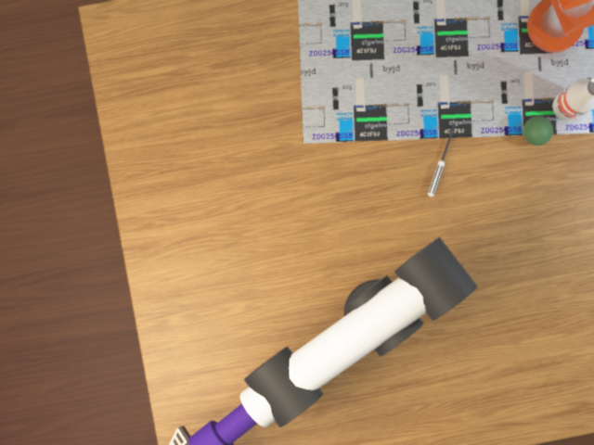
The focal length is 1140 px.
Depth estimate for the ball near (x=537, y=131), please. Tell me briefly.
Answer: The depth of the ball near (x=537, y=131) is 2.17 m.
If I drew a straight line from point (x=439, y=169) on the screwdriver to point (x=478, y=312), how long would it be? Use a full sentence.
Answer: Going straight from point (x=439, y=169) on the screwdriver to point (x=478, y=312) covers 0.29 m.
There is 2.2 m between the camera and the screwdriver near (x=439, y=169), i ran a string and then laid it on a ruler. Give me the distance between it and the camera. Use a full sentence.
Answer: The z-distance from the camera to the screwdriver near (x=439, y=169) is 2.2 m.
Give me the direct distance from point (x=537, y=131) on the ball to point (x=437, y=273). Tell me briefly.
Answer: Point (x=537, y=131) on the ball and point (x=437, y=273) are 0.43 m apart.
